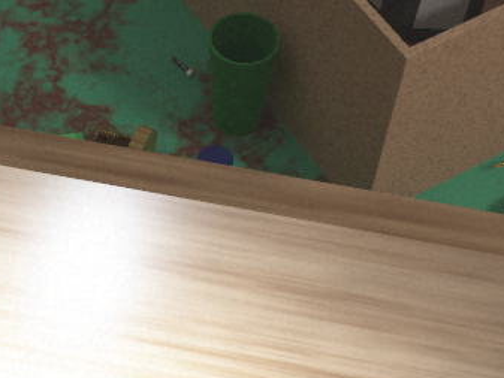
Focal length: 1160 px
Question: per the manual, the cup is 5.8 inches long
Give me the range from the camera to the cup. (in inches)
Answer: ~52.9 inches.

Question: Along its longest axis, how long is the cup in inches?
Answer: 5.8 inches.

